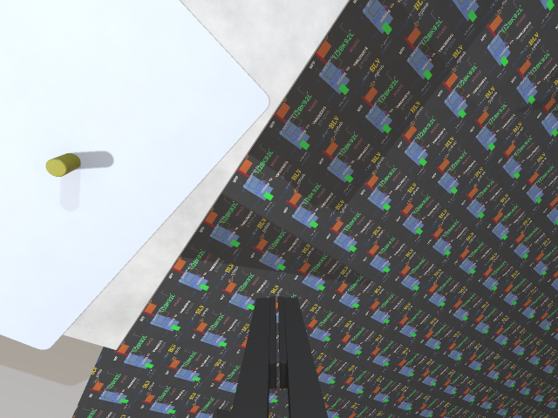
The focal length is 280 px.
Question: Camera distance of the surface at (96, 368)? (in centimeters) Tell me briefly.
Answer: It's about 134.7 cm away.

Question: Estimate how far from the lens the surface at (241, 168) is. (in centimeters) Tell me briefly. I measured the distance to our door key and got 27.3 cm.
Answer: Roughly 114.2 cm.

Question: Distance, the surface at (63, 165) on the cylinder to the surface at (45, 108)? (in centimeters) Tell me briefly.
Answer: Looks like 7.1 cm.

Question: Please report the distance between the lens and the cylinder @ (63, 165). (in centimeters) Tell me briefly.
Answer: Close to 30.5 cm.

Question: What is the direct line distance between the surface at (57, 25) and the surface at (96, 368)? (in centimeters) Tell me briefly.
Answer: 157.4 cm

